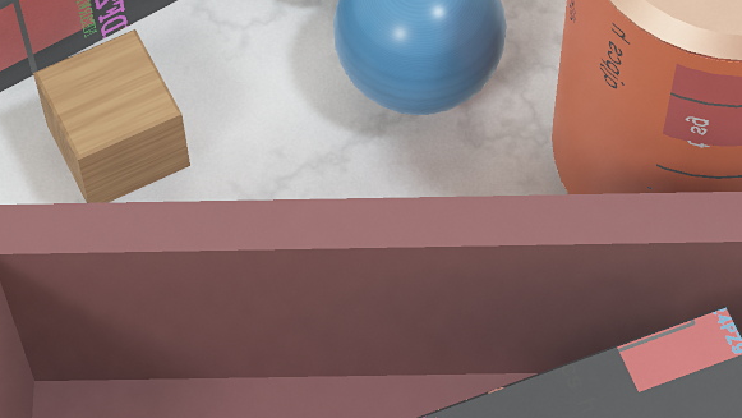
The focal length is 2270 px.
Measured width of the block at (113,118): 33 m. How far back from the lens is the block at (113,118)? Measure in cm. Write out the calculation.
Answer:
33 m can't be right, so I'll go by the picture.
Physical size ≈ 3.3 cm
Edges: (57, 144), (169, 93)
Apparent size = √((169 − 57)² + (144 − 93)²) = 123 px
Distance from the camera = focal length × physical size ÷ apparent size = 2270 × 3.3 ÷ 123 = 60.9 cm
